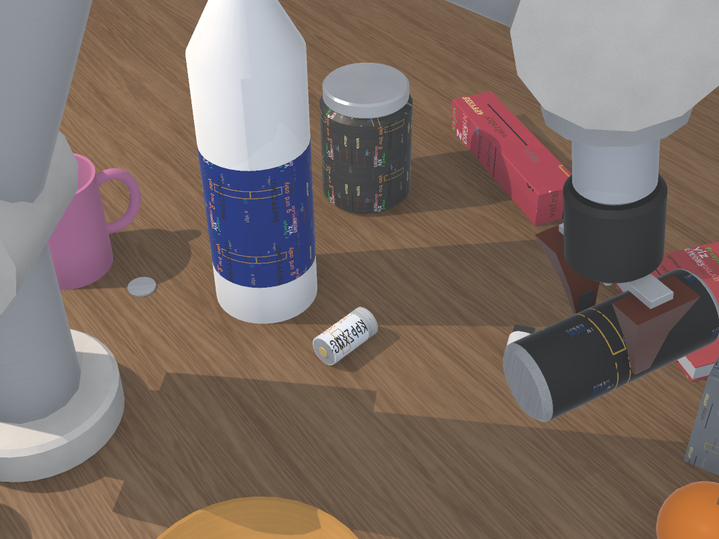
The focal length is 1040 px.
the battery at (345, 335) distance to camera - 82.4 centimeters.
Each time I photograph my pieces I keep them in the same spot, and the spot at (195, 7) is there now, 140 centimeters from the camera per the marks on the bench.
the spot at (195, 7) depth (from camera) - 140 centimeters.
